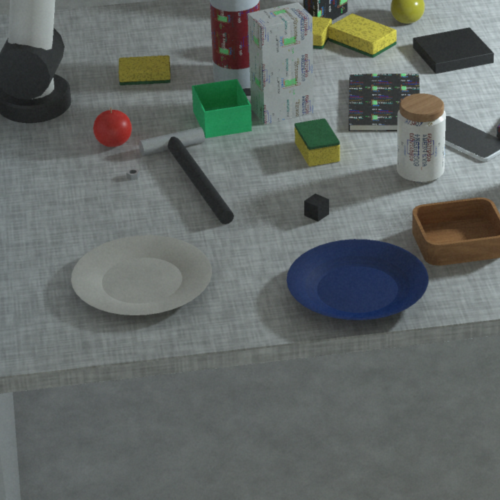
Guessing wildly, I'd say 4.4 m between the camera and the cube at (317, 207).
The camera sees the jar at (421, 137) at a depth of 3.1 m.
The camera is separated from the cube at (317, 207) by 3.1 m.
